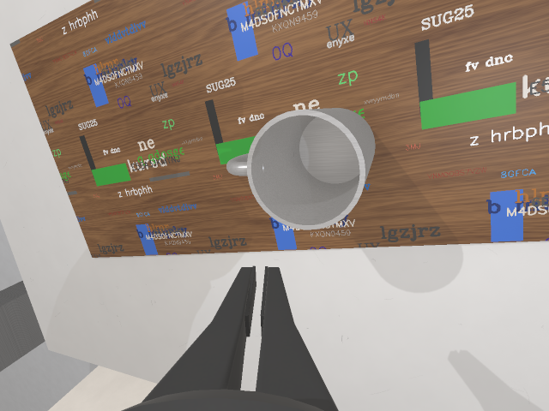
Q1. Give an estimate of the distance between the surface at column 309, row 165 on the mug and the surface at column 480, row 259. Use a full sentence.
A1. A straight line from the surface at column 309, row 165 on the mug to the surface at column 480, row 259 would be 17.5 centimeters long.

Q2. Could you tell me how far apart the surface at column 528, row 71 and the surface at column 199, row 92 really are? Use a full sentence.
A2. Between the surface at column 528, row 71 and the surface at column 199, row 92, the distance is 27.8 centimeters.

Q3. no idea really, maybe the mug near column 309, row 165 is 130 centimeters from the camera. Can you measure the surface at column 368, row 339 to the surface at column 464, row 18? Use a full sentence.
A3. The surface at column 368, row 339 and the surface at column 464, row 18 are 30.9 centimeters apart.

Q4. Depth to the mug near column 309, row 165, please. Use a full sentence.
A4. The scene depth at the mug near column 309, row 165 is 28.7 centimeters.

